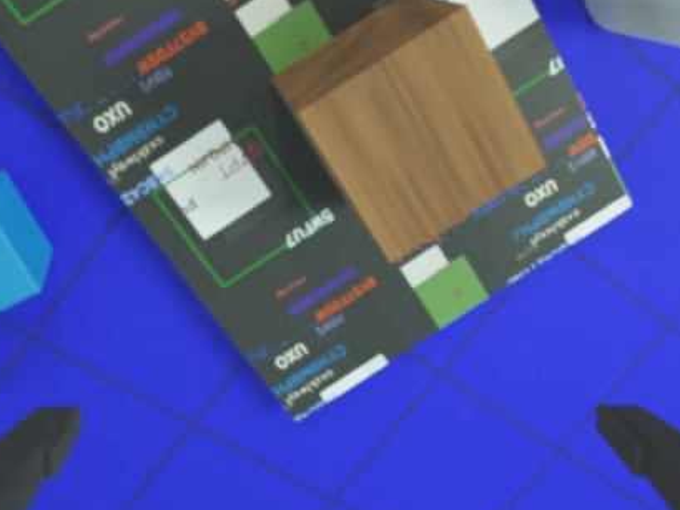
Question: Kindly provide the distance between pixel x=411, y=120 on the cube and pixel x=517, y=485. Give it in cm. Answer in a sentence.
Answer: From pixel x=411, y=120 on the cube to pixel x=517, y=485 it is 17.4 cm.

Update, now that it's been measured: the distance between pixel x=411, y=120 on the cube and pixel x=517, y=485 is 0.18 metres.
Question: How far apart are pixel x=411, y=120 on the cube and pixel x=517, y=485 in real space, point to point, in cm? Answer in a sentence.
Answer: The 3D distance between pixel x=411, y=120 on the cube and pixel x=517, y=485 comes to 18 cm.

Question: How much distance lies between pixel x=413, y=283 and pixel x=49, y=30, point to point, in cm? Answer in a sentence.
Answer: The direct distance between pixel x=413, y=283 and pixel x=49, y=30 works out to 13.4 cm.

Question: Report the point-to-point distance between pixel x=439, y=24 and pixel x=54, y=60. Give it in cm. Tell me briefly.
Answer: The distance from pixel x=439, y=24 to pixel x=54, y=60 is 10.4 cm.

